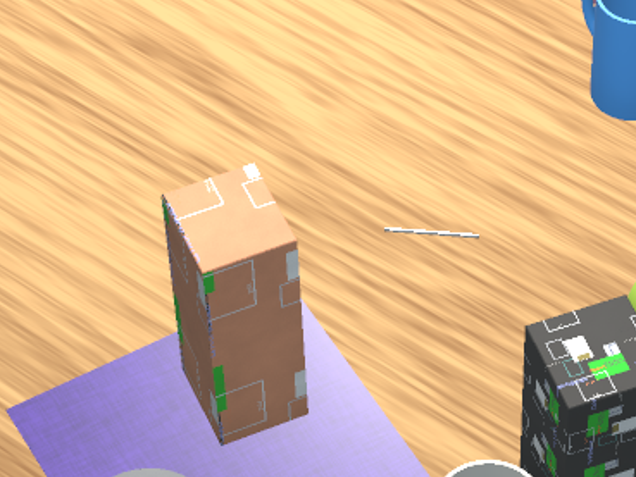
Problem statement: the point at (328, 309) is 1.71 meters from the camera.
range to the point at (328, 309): 1.71 meters
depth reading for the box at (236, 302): 1.55 meters
